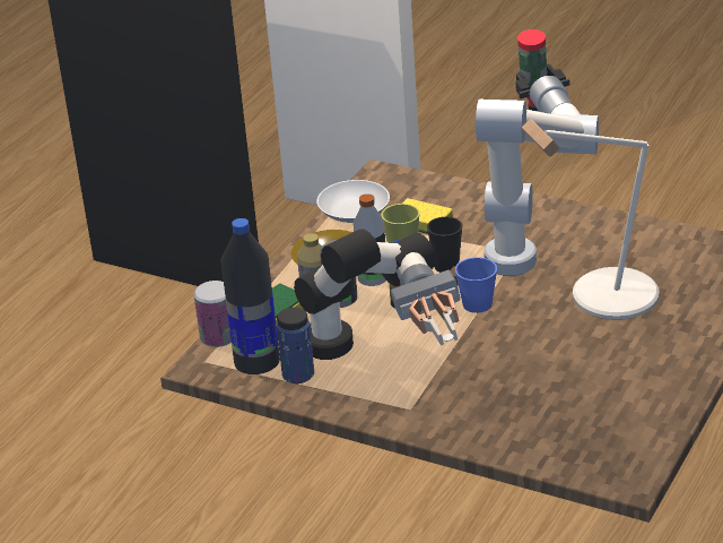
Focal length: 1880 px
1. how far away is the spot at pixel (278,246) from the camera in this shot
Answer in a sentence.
That's 5.32 m.
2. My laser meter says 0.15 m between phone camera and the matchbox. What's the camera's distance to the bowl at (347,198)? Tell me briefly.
4.04 m or so.
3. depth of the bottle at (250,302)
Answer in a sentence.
I'd estimate 3.46 m.
